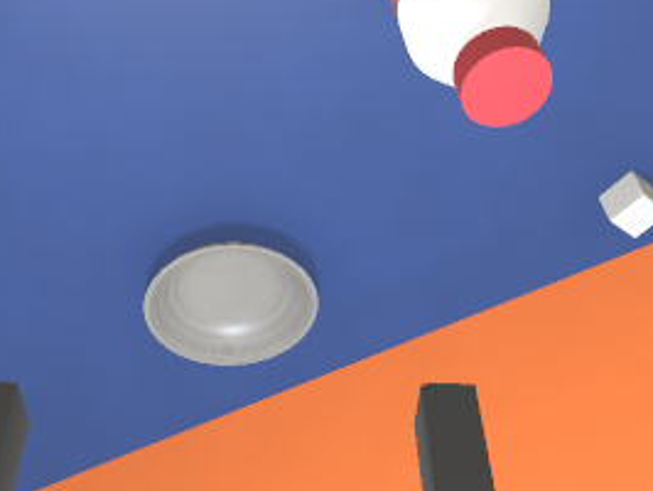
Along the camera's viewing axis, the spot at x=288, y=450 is 0.835 m out.
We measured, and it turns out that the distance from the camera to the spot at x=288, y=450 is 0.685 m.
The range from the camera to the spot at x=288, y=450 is 0.685 m.
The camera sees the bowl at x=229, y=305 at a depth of 0.452 m.
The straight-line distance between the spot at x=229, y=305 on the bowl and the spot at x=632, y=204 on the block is 0.197 m.
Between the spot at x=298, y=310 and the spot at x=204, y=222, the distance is 0.068 m.
